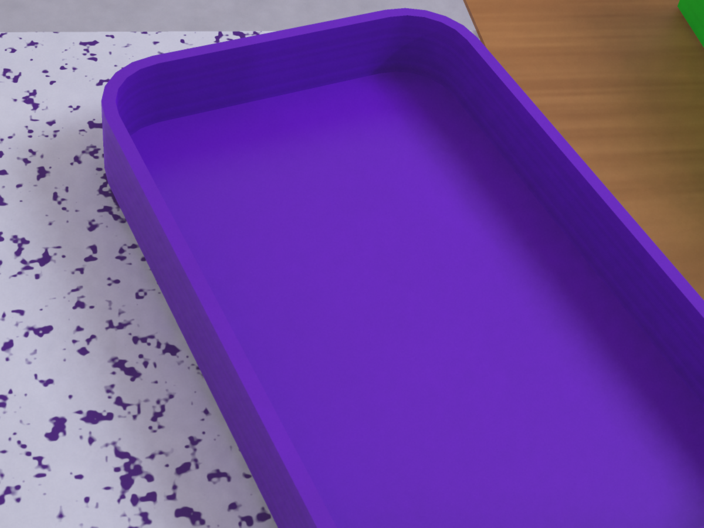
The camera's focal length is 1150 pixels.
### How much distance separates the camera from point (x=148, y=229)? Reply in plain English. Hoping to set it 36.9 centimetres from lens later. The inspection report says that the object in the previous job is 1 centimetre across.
Seen from the camera, point (x=148, y=229) lies at a depth of 31.7 centimetres.

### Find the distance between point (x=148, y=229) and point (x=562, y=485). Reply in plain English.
Point (x=148, y=229) and point (x=562, y=485) are 13 centimetres apart.

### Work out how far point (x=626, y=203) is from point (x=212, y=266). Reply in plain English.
The straight-line distance between point (x=626, y=203) and point (x=212, y=266) is 13.7 centimetres.

